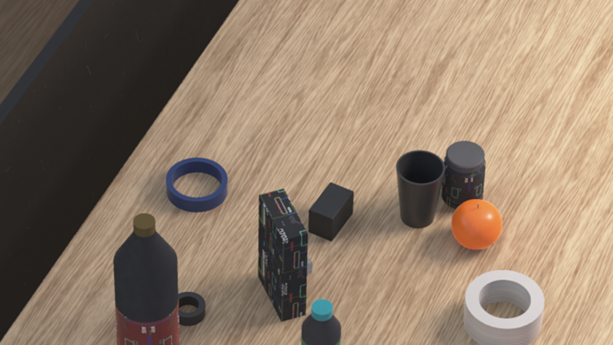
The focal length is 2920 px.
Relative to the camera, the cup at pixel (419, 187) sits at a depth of 4.3 m.
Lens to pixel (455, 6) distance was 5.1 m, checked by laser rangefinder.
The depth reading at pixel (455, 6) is 5.1 m.
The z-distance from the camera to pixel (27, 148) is 4.7 m.
